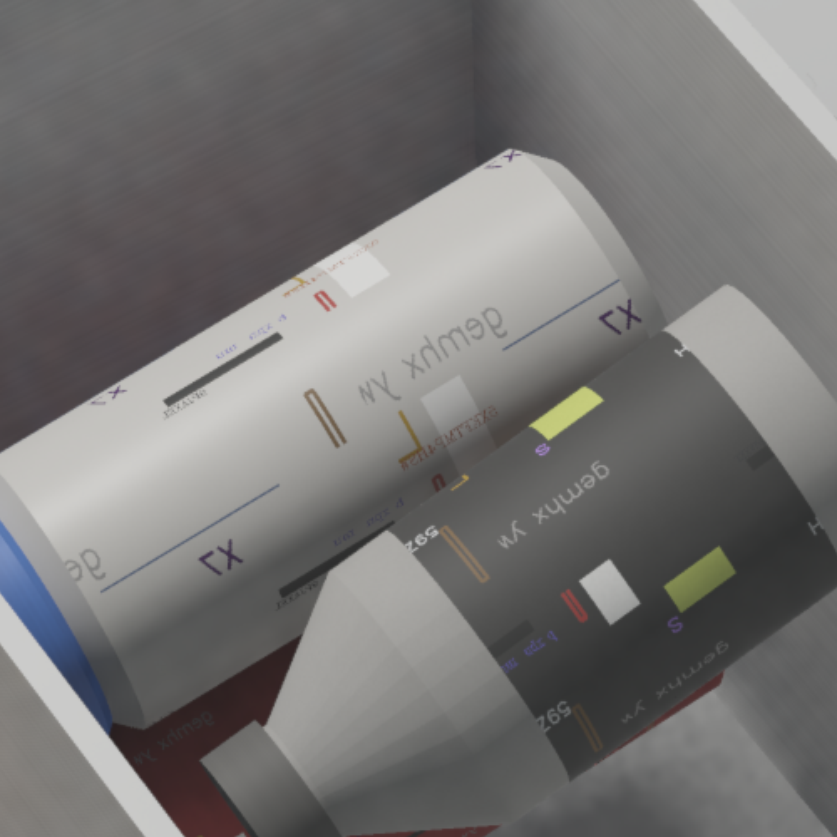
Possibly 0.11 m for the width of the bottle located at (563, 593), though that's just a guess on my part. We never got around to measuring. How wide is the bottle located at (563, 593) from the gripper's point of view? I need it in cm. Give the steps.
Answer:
Depth ≈ 136.5 cm
Opposite edges: (446, 486), (629, 737)
Span in the image = sqrt((629 - 446)^2 + (737 - 486)^2) = 311 px
Focal length ≈ 7260 px
Real span = depth * span in the image / focal length = 136.5 * 311 / 7260 = 5.8 cm
